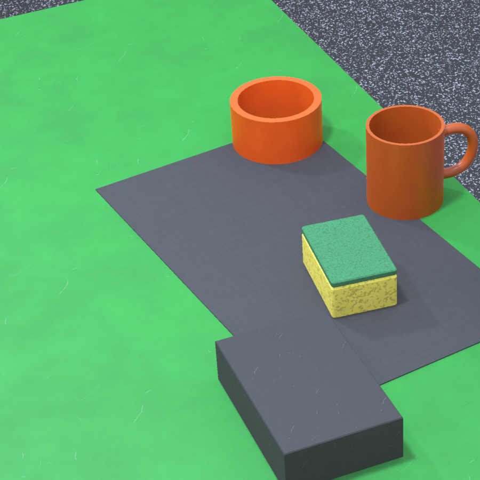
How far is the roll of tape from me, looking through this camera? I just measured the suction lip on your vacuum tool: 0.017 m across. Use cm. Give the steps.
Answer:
Actual span ≈ 8.9 cm
Opposite edges: (231, 121), (321, 118)
Span in pixels = √((321 − 231)² + (121 − 118)²) = 90 px
Focal length ≈ 1600 px
Distance = focal length × actual span / span in pixels = 1600 × 8.9 / 90 = 158.2 cm
